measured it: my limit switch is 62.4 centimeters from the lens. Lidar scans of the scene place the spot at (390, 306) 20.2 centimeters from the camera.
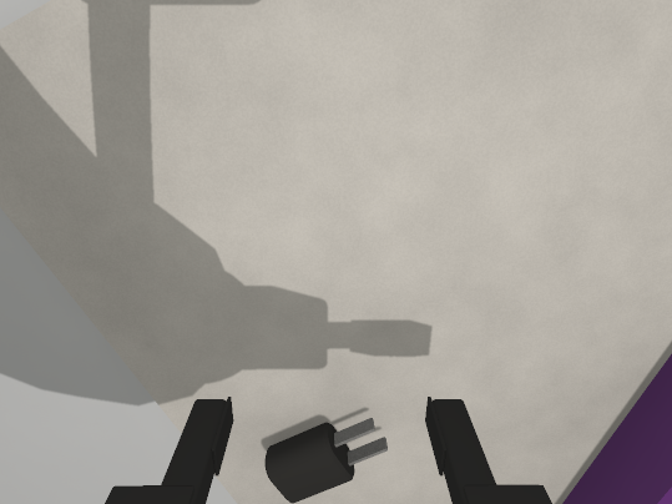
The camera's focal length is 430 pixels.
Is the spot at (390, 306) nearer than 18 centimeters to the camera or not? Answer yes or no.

no

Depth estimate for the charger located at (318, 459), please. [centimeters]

21.3 centimeters from the camera.

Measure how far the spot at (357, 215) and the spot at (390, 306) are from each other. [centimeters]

4.8 centimeters

